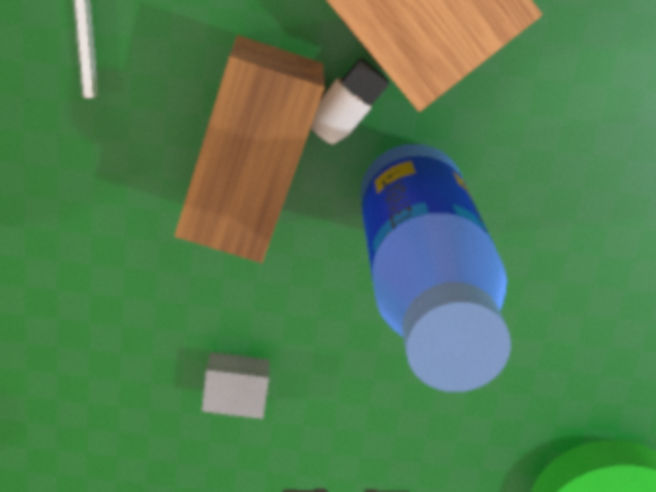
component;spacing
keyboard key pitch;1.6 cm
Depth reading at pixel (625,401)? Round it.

43 cm

